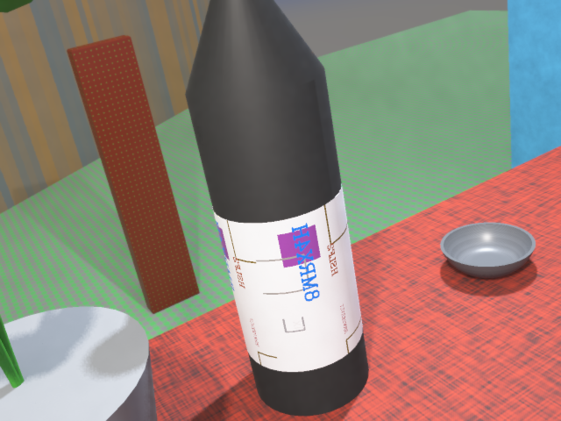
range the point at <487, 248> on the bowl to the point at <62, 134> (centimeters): 337.6
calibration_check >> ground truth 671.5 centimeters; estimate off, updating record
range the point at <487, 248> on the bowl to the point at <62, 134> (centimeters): 671.5
